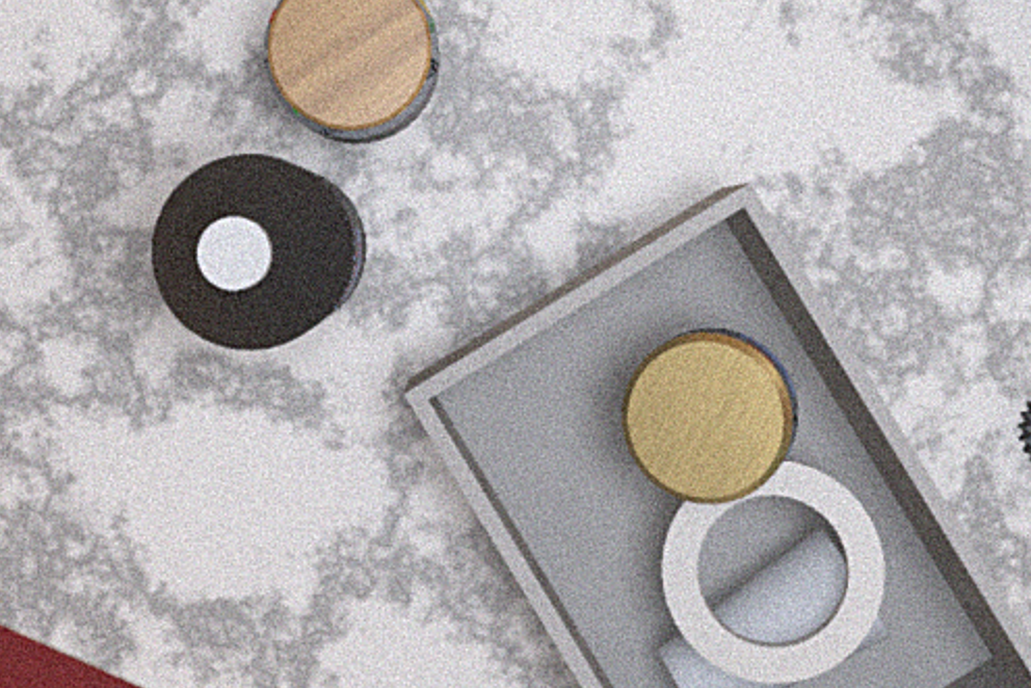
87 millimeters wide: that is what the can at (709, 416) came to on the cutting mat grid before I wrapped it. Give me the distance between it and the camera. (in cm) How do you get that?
Real size ≈ 8.7 cm (from the question)
Endpoints: (648, 477), (771, 354)
Size in the image = √((771 - 648)² + (477 - 354)²) = 174 px
Focal length ≈ 2370 px
Depth = focal length × real size / size in the image = 2370 × 8.7 / 174 = 118.5 cm
